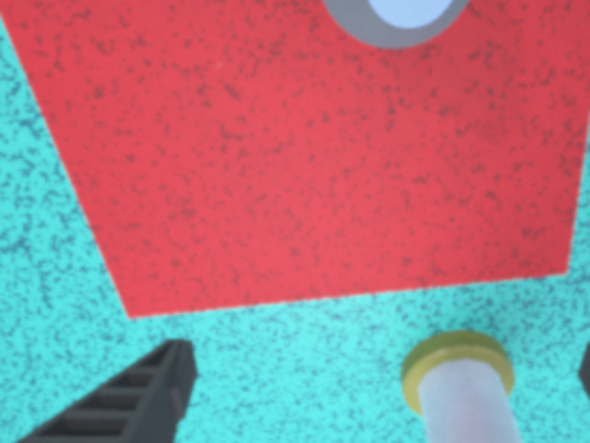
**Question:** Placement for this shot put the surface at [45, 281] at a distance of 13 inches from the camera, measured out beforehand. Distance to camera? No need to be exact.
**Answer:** 13 inches

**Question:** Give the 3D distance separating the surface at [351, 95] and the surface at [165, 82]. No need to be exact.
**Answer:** 3 inches

